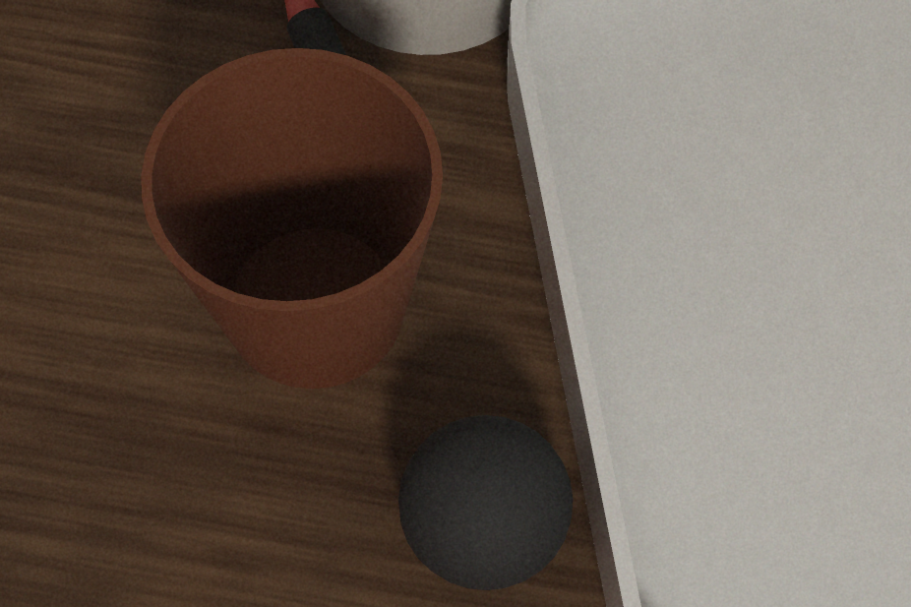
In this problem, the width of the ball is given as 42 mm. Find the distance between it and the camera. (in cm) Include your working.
Real size = 4.2 cm (from the question)
Endpoints: (424, 441), (547, 564)
Size in the image = √((547 − 424)² + (564 − 441)²) = 174 px
Focal length ≈ 1630 px
Distance = focal length × real size ÷ size in the image = 1630 × 4.2 ÷ 174 = 39.3 cm
